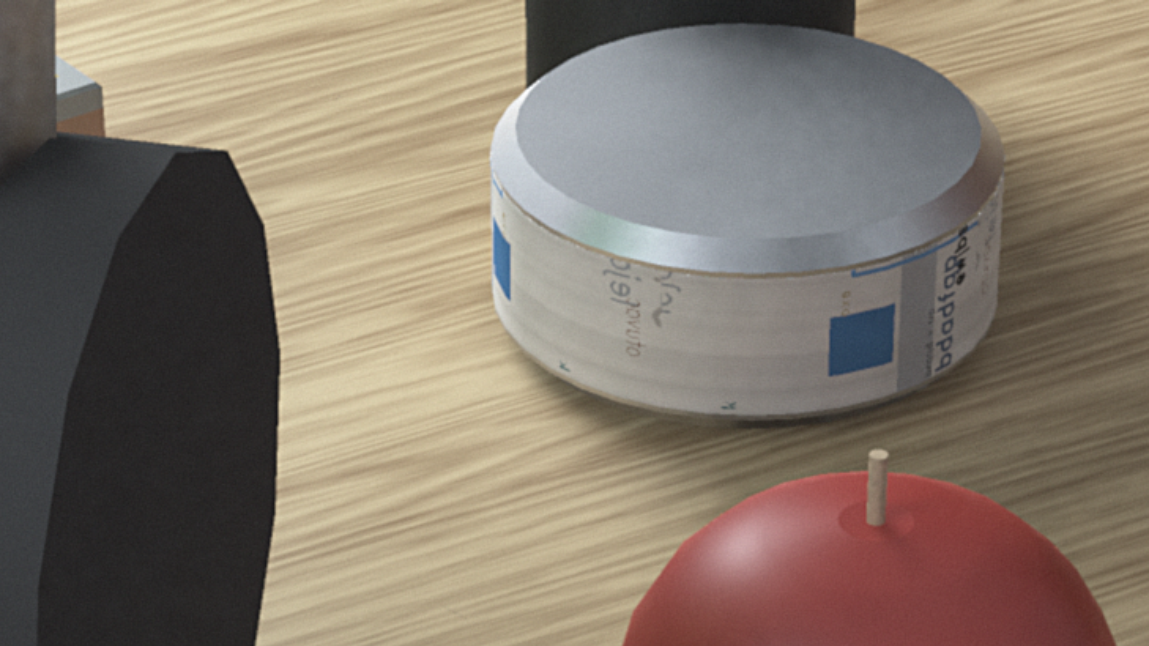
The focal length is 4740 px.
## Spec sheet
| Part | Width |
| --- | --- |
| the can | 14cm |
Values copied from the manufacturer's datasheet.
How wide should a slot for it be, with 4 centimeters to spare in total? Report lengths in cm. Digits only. 18
